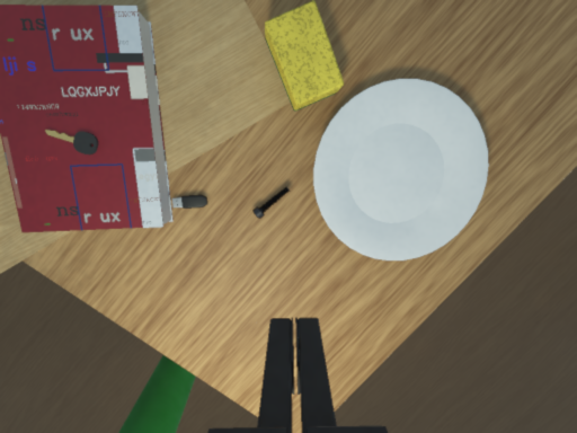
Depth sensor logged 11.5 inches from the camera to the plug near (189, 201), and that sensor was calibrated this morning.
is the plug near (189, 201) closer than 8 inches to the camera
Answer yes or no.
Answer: No.
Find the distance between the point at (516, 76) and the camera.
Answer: 11.8 inches.
